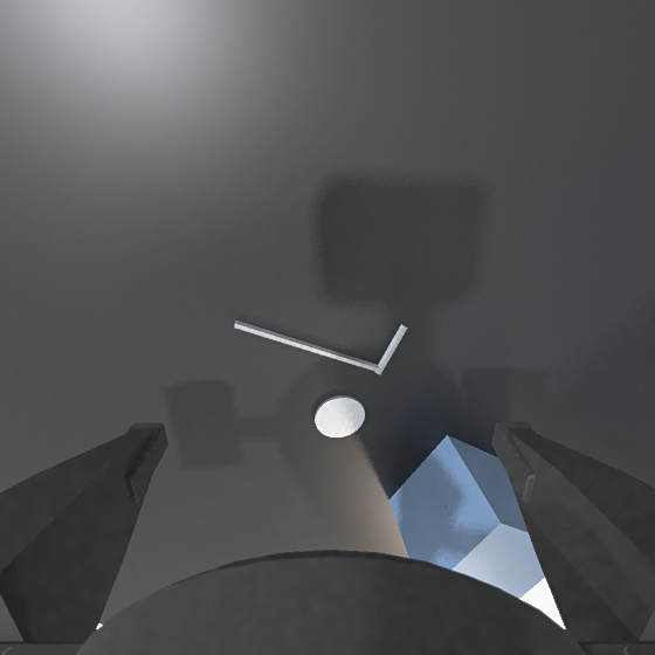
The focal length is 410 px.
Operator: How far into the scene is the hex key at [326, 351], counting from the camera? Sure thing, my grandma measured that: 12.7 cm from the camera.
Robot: 12.7 cm
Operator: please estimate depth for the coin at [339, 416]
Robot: 14.1 cm
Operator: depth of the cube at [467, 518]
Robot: 13.3 cm
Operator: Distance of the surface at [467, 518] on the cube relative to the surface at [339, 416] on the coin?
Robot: 5.2 cm
